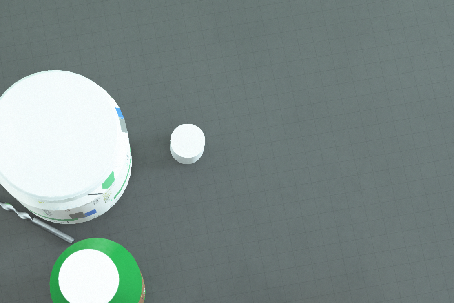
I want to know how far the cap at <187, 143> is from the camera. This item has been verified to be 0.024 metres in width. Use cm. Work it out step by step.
True span: about 2.4 cm, as given
Edge pixels: (170, 143), (204, 143)
Span in pixels = 204 - 170 = 34 px
Focal length: about 870 px
Distance from the camera = focal length * true span / span in pixels = 870 * 2.4 / 34 = 61.4 cm
